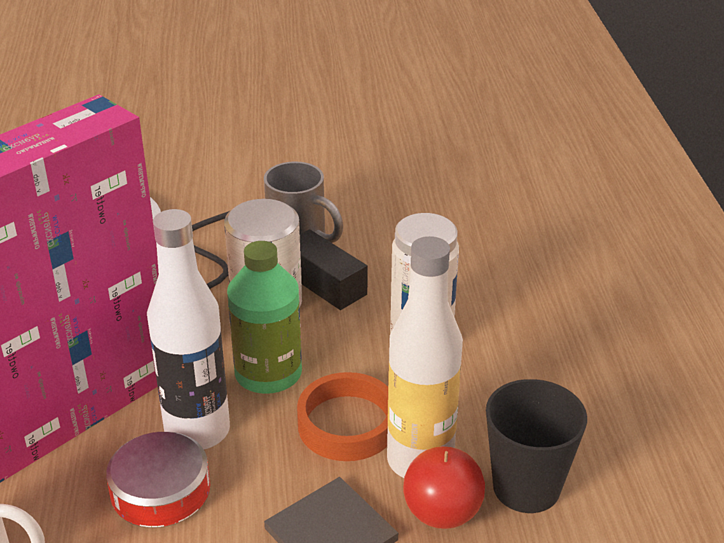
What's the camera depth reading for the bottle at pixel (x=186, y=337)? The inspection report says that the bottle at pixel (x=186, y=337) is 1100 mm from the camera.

1100 mm

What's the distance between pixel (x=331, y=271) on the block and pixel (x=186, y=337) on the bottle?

308 mm

